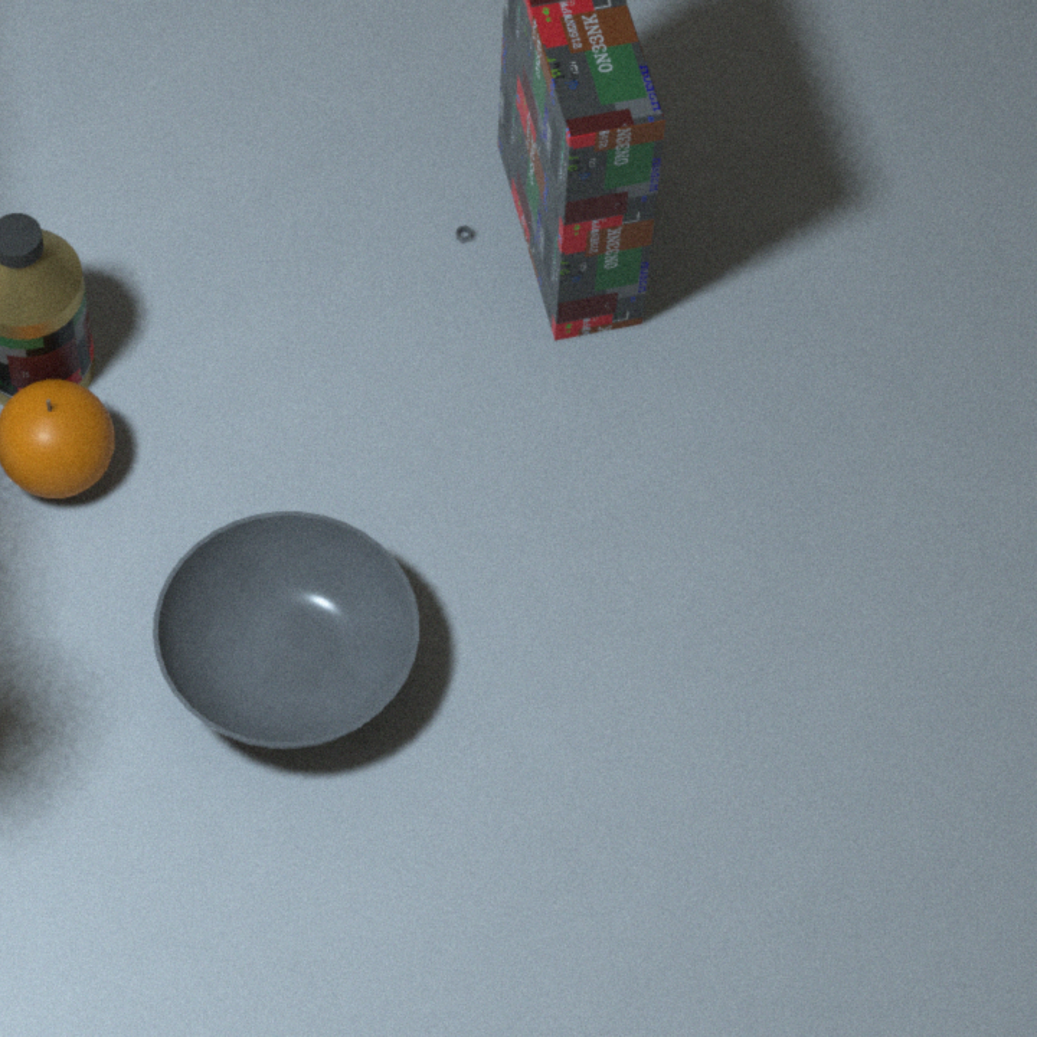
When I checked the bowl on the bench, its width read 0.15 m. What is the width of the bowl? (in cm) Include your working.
Physical size = 15.0 cm (from the question)
No estimate is needed, so the answer is 15.0 cm.
